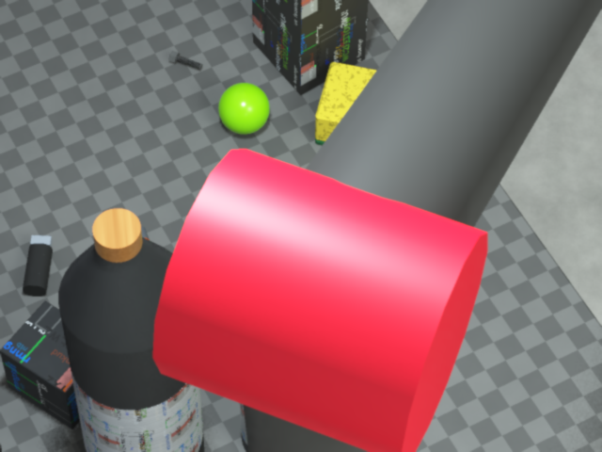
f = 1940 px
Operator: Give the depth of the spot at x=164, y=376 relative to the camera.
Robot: 128.4 cm
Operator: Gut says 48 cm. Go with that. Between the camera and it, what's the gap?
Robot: 128.4 cm
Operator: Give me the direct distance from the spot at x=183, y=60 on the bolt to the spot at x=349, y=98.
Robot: 15.8 cm
